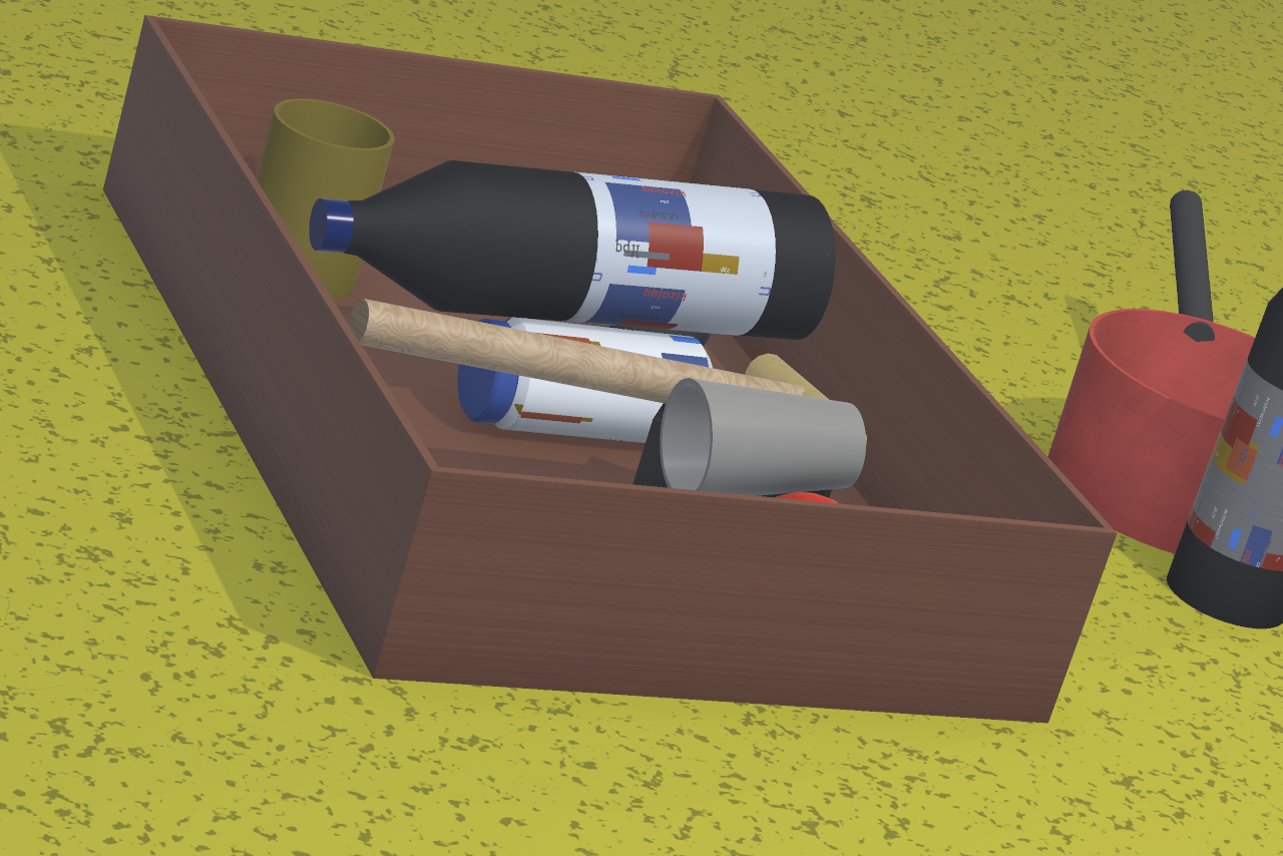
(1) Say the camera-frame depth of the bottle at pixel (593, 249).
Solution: 2.27 m.
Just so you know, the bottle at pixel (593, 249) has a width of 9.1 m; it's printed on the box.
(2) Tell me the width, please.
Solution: It looks closer to 0.09 m, so I'd double-check that 9.1 m.
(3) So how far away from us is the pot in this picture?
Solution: 2.41 m.
